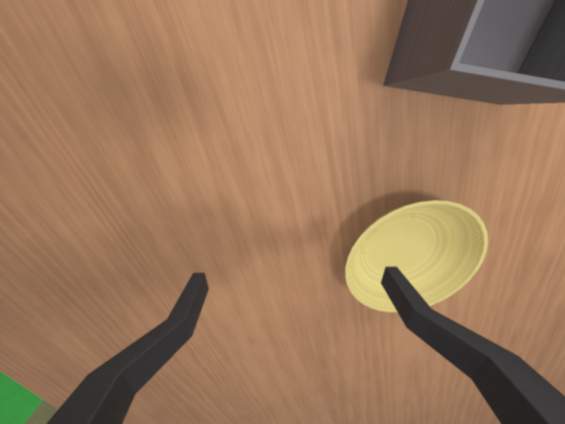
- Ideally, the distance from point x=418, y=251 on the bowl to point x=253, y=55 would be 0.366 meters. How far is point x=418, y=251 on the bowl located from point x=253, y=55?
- 0.246 meters.
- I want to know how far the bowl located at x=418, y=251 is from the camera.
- 0.23 meters.
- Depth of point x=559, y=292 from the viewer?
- 0.271 meters.
